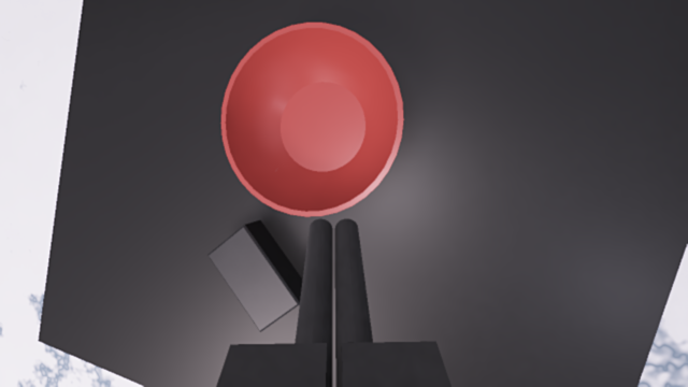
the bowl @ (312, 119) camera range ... 248 millimetres.
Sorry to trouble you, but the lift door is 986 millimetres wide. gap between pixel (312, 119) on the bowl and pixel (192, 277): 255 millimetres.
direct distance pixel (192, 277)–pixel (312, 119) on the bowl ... 255 millimetres.
